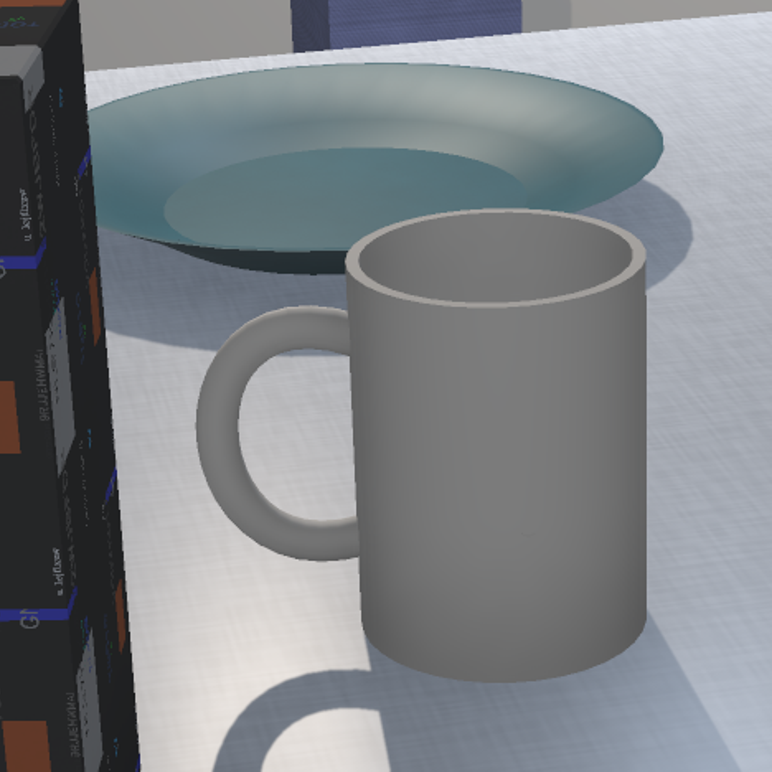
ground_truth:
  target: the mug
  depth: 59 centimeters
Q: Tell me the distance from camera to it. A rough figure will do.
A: 59 centimeters
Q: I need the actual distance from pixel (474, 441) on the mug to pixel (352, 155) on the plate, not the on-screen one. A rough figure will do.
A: 41 centimeters
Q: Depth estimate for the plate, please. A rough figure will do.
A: 99 centimeters
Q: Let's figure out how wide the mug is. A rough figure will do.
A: 10 centimeters
